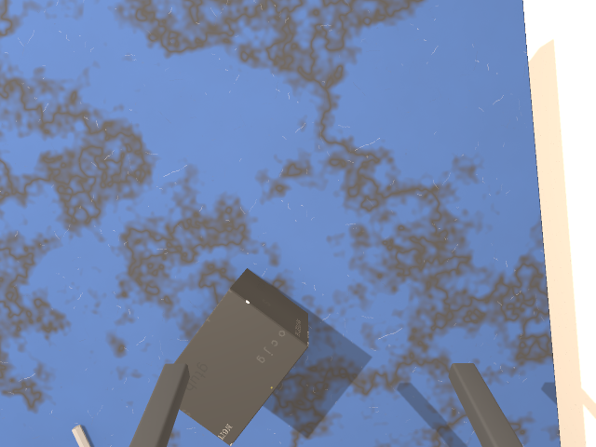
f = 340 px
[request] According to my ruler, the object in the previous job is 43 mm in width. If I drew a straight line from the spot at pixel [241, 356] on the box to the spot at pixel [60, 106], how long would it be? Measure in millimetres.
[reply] 263 mm.
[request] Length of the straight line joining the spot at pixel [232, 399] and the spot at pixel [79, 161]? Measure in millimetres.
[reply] 238 mm.
